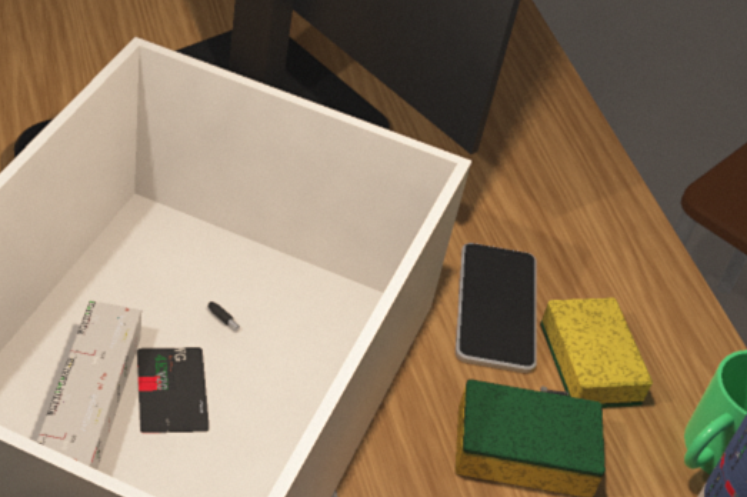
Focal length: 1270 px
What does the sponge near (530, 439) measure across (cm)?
7.6 centimetres wide.
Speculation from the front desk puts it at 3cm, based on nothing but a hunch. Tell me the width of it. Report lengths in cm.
My estimate is 7.6 centimetres.
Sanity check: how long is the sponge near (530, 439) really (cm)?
Estimated 11.3 centimetres.
